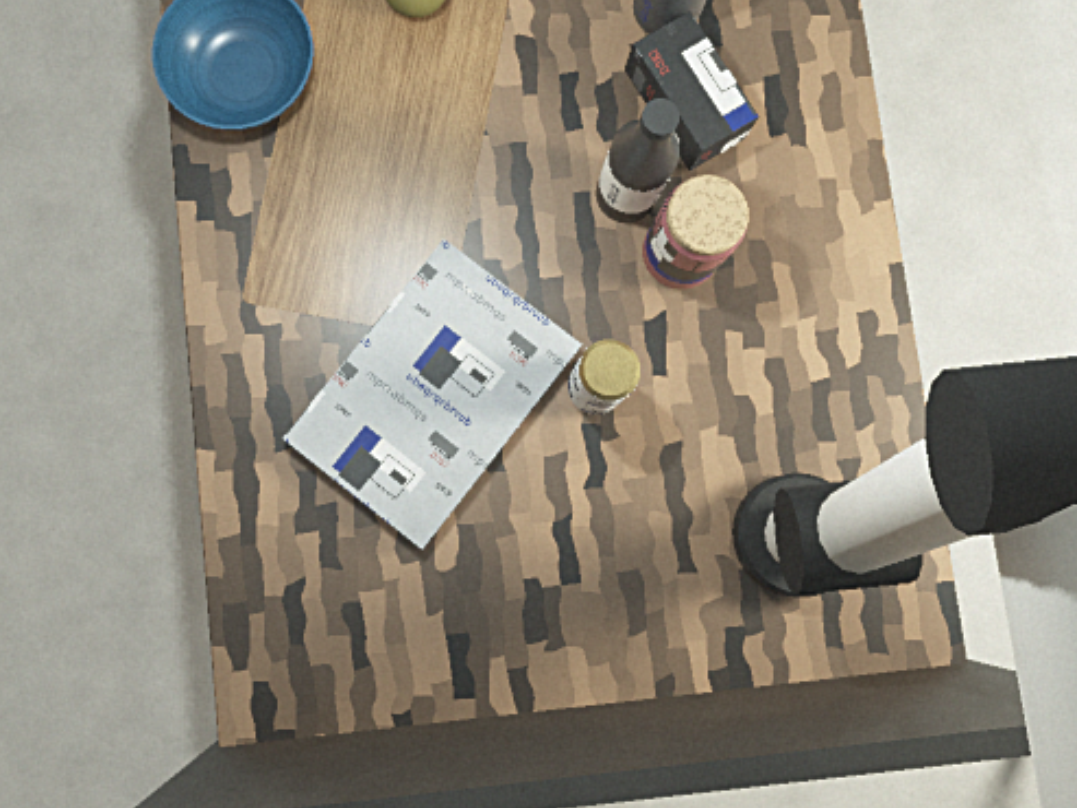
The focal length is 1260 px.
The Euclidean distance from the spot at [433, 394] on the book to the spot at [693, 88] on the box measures 14.8 inches.
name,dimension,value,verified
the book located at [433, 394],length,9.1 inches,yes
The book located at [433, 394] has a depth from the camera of 44.7 inches.
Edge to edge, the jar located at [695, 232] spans 2.8 inches.
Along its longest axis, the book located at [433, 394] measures 9.1 inches.
